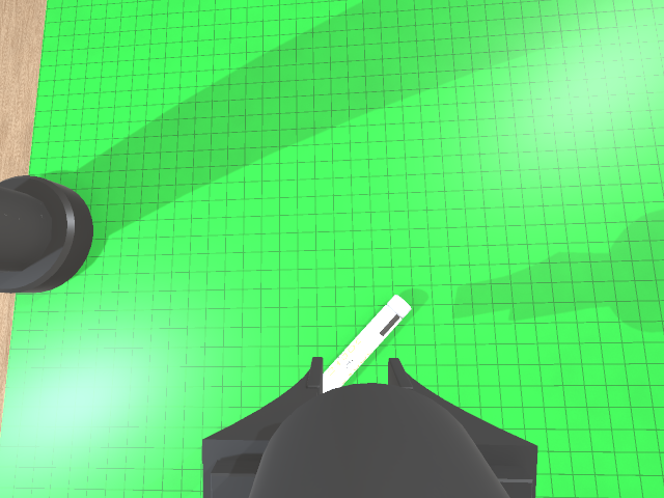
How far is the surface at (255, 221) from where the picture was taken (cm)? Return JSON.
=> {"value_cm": 24.4}
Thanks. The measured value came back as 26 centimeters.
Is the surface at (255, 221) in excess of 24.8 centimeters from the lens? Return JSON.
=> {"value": true}
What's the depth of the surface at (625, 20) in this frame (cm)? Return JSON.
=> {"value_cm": 26.2}
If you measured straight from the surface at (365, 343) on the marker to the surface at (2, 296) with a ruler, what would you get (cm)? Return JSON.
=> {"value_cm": 163.1}
